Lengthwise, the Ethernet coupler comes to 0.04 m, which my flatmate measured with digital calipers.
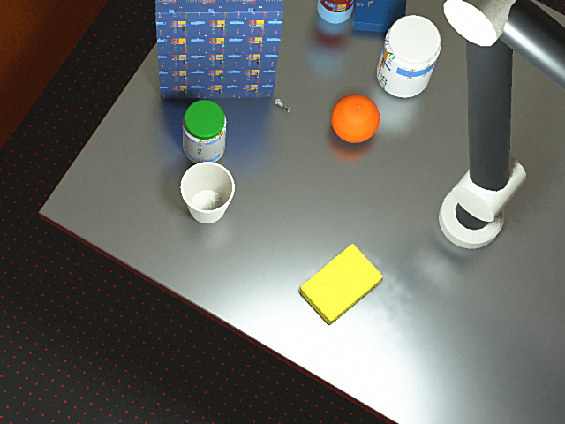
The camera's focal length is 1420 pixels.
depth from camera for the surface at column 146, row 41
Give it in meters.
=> Roughly 3.18 m
